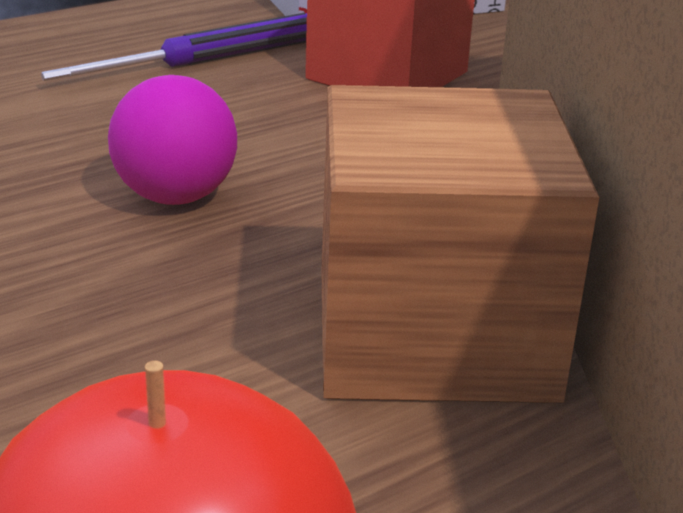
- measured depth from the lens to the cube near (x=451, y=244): 24 cm.
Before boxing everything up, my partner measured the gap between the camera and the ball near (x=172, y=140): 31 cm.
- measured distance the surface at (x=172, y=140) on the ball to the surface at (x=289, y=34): 15 cm.
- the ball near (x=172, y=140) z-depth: 31 cm.
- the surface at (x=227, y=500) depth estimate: 15 cm.
